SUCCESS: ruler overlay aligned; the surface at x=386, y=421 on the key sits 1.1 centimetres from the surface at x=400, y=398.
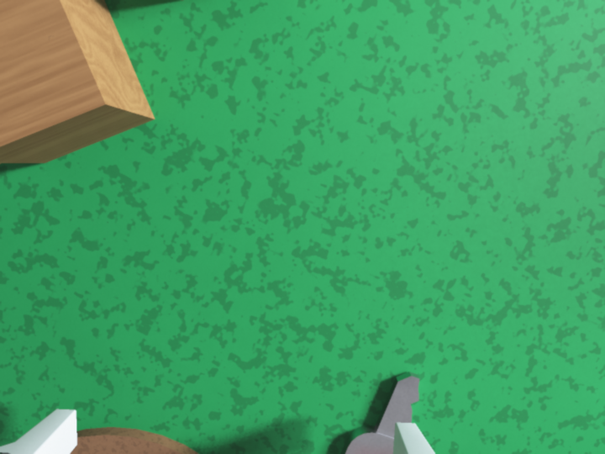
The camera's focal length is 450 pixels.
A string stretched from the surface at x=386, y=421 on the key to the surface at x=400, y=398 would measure 1.1 centimetres.
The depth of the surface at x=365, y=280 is 17.4 centimetres.
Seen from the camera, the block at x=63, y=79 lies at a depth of 11.9 centimetres.
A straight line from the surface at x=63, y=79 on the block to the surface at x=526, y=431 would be 20.9 centimetres long.
